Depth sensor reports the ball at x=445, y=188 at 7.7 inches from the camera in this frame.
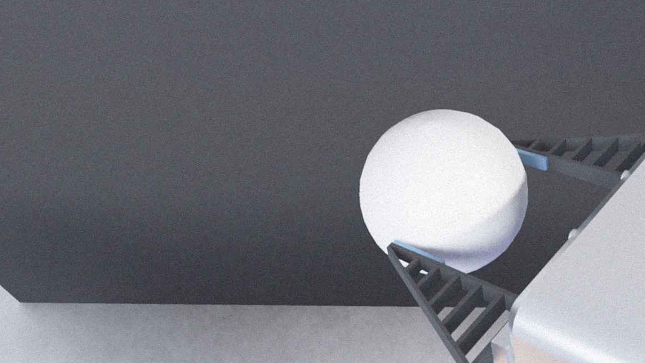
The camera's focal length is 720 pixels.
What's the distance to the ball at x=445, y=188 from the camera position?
You said it's 7.7 inches.
